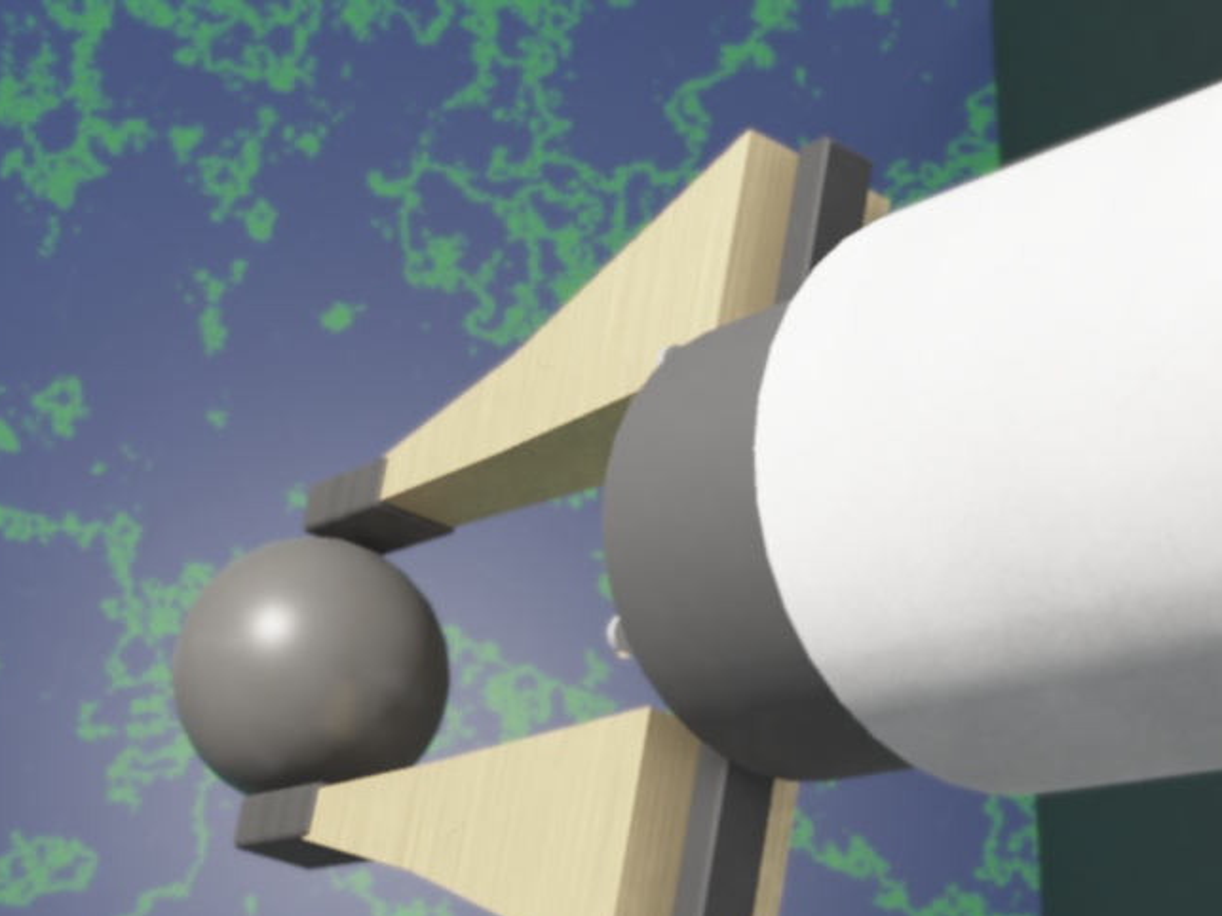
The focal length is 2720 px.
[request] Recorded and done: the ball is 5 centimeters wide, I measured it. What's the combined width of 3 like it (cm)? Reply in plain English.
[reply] That comes to 15 centimeters.
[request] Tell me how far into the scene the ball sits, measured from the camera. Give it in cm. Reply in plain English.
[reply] The ball is at a depth of 48 centimeters.
